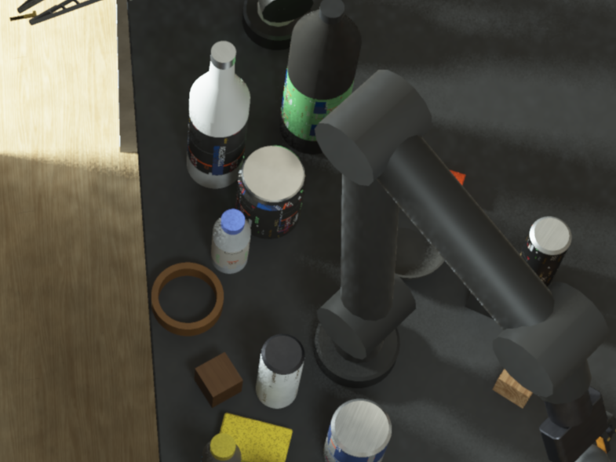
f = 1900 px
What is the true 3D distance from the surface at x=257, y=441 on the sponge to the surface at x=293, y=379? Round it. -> 0.1m
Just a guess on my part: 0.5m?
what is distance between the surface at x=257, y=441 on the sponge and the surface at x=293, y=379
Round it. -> 0.1m
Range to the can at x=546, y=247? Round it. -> 2.4m
